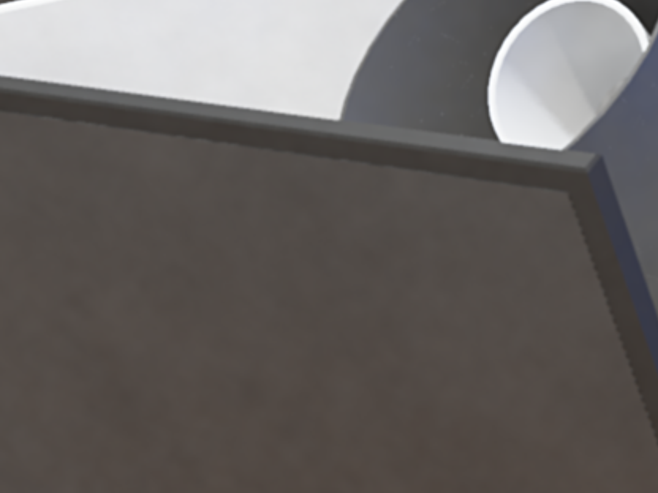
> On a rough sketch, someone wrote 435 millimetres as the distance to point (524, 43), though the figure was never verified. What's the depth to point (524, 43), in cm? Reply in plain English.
Looks like 133.9 centimeters.
